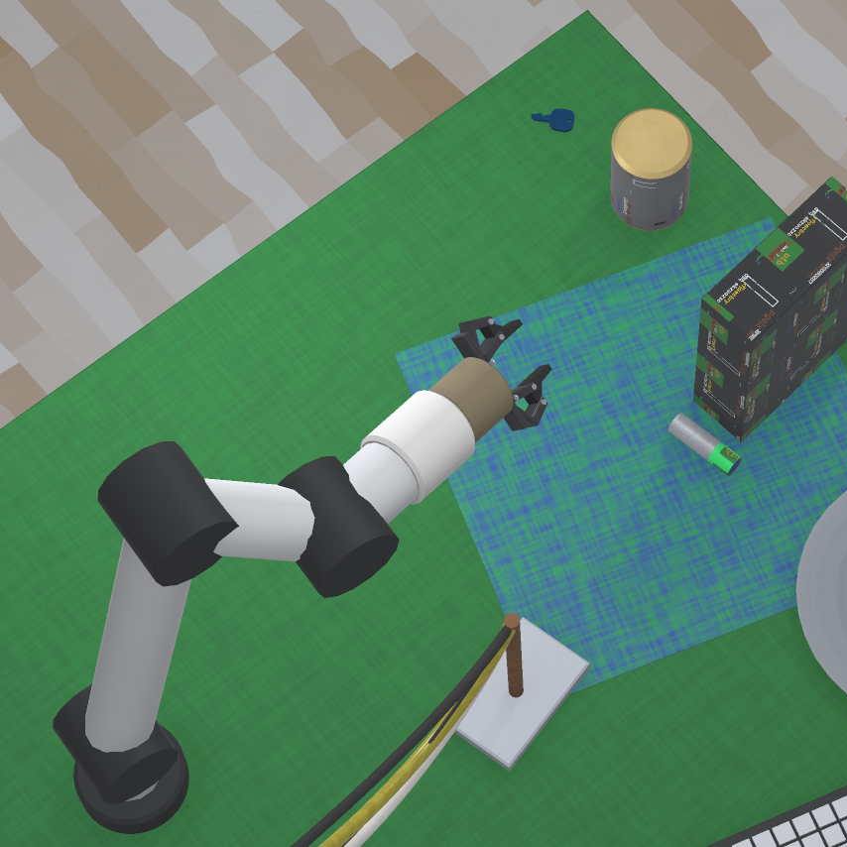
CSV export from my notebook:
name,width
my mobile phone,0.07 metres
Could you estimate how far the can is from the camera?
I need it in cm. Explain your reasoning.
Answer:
Actual size ≈ 7.2 cm
Edge pixels: (611, 168), (690, 170)
Size in the image = √((690 − 611)² + (170 − 168)²) = 79 px
Focal length ≈ 3020 px
Distance = focal length × actual size / size in the image = 3020 × 7.2 / 79 = 275.2 cm
